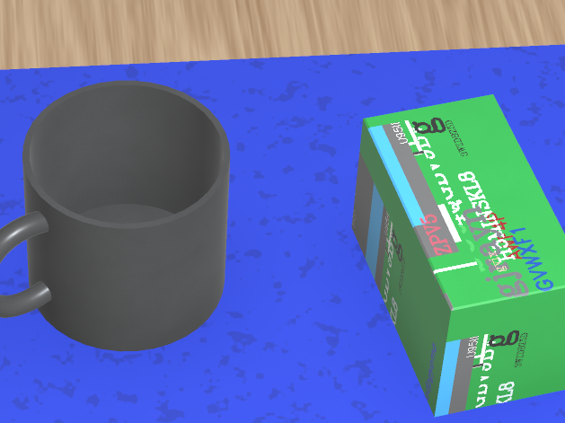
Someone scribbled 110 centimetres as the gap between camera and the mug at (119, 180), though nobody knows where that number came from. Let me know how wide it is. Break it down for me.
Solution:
Distance from the camera: about 103.4 cm
Edge pixels: (23, 183), (225, 246)
Span in the image = sqrt((225 - 23)^2 + (246 - 183)^2) = 212 px
Focal length: about 2370 px
Real span = distance from the camera * span in the image / focal length = 103.4 * 212 / 2370 = 9.2 cm
